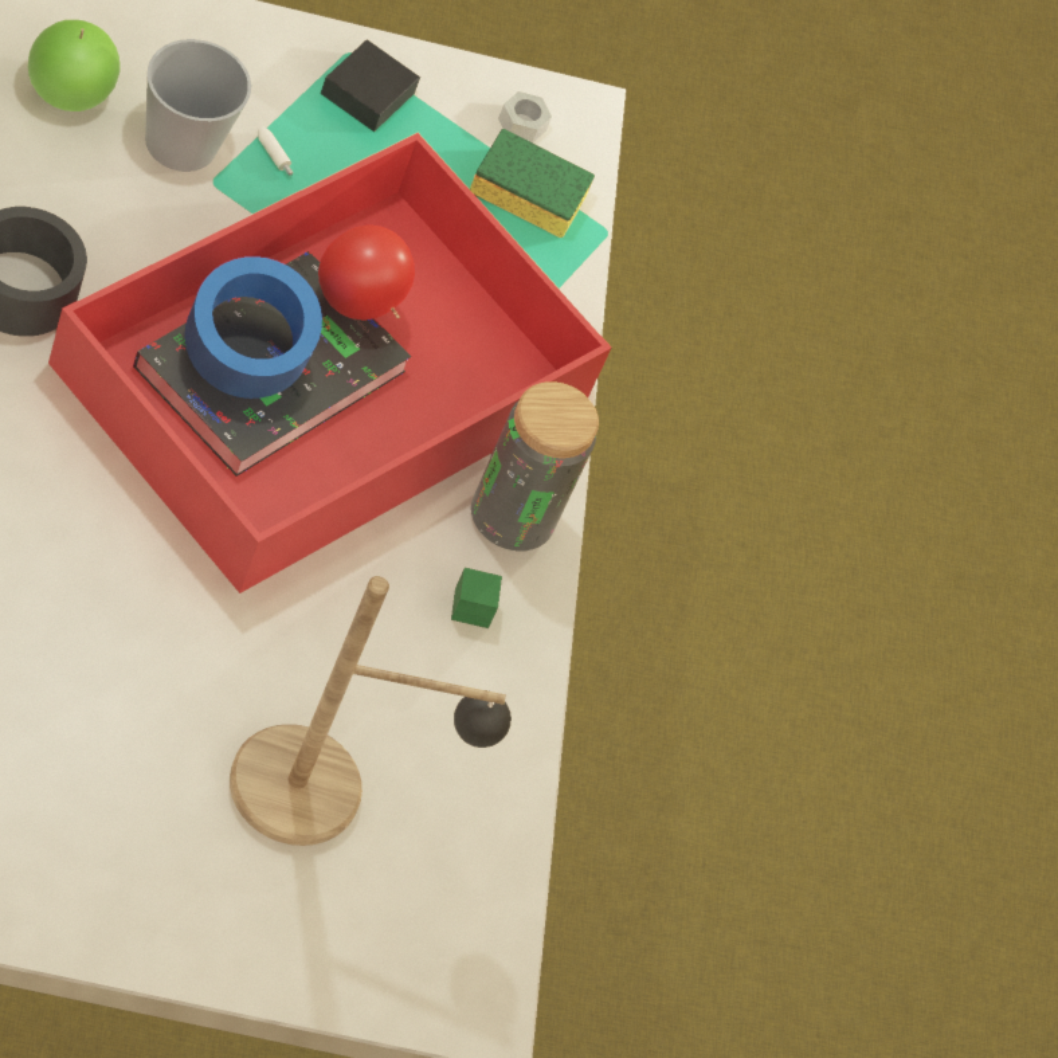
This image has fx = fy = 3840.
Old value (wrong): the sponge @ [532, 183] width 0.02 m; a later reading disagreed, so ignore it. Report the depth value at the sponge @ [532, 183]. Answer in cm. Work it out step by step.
Physical span ≈ 9.2 cm
Endpoints: (484, 159), (579, 206)
Span in the image = √((579 − 484)² + (206 − 159)²) = 106 px
Distance from the camera = focal length × physical span ÷ span in the image = 3840 × 9.2 ÷ 106 = 333.3 cm
